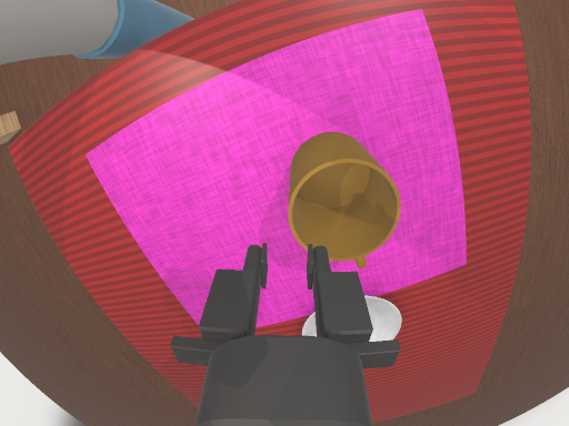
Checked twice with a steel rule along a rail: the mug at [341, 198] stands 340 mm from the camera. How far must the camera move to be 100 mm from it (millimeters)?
240
